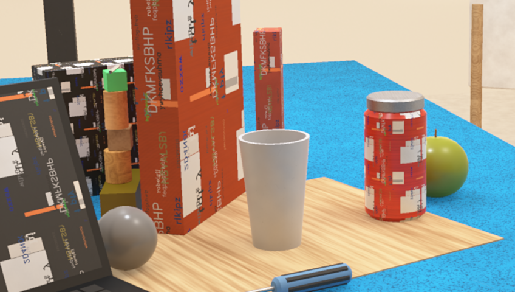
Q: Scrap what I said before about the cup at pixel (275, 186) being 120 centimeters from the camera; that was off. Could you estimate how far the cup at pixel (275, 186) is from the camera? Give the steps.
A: Real size ≈ 12.9 cm
Edges: (274, 129), (274, 250)
Apparent size = 250 - 129 = 121 px
Focal length ≈ 990 px
Distance from the camera = focal length * real size / apparent size = 990 * 12.9 / 121 = 105.5 cm
